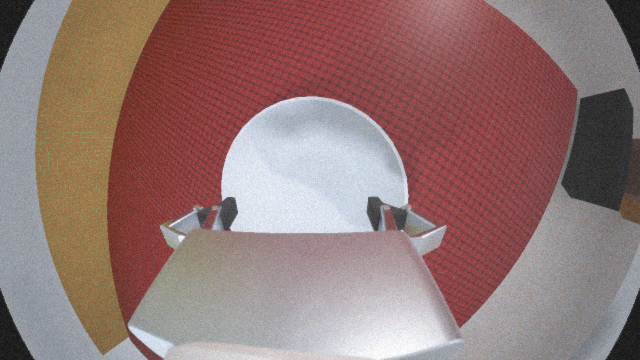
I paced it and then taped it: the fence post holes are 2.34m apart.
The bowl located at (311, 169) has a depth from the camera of 0.22m.
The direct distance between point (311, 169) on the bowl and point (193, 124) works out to 0.19m.
